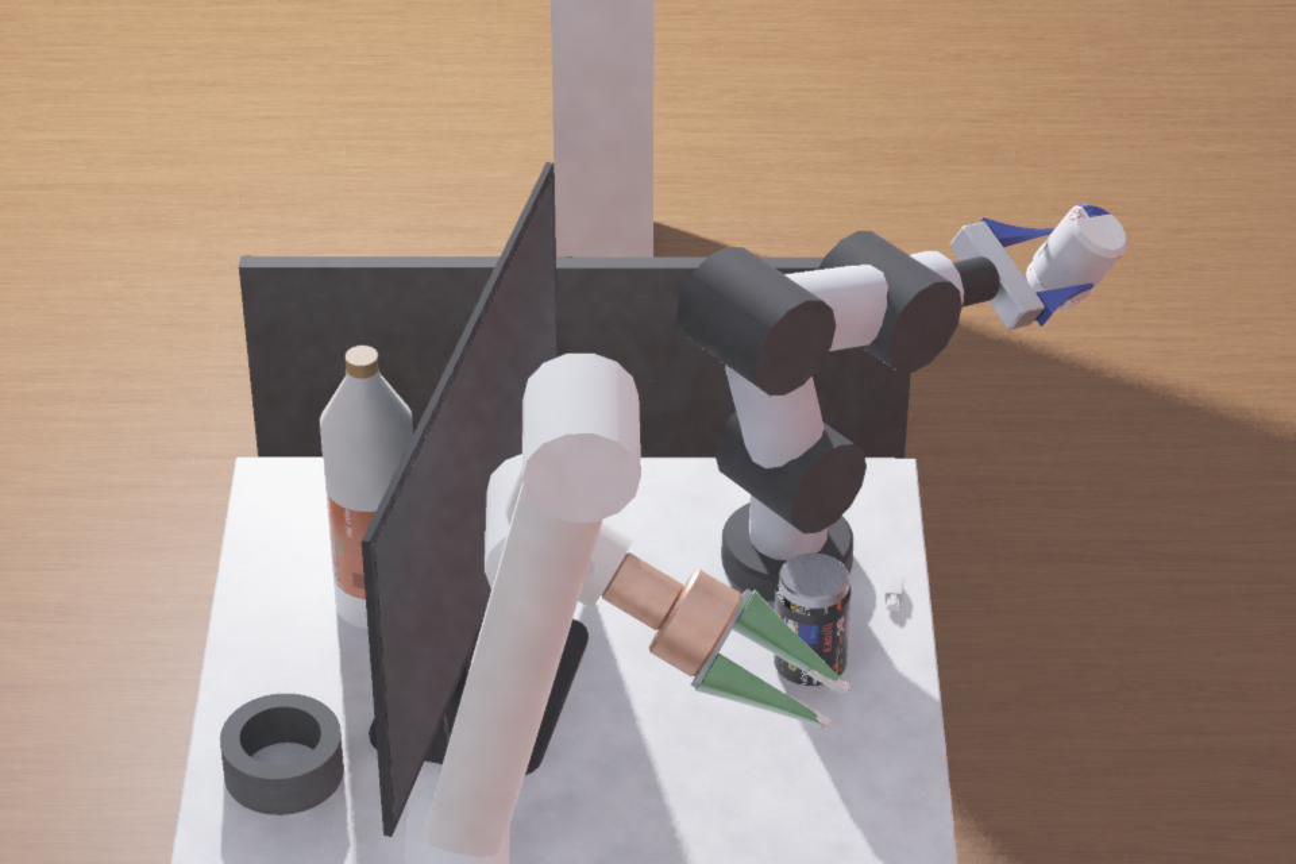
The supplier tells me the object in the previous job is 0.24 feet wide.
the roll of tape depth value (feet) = 9
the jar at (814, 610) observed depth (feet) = 10
